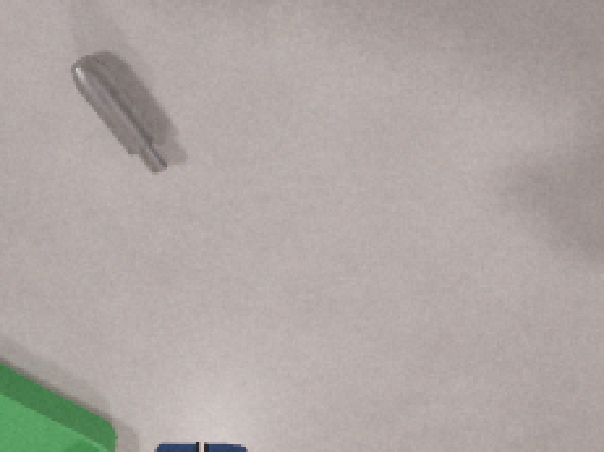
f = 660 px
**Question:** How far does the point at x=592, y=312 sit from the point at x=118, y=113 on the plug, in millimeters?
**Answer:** 272

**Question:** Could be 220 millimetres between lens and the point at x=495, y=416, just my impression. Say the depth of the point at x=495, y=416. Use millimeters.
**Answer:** 399

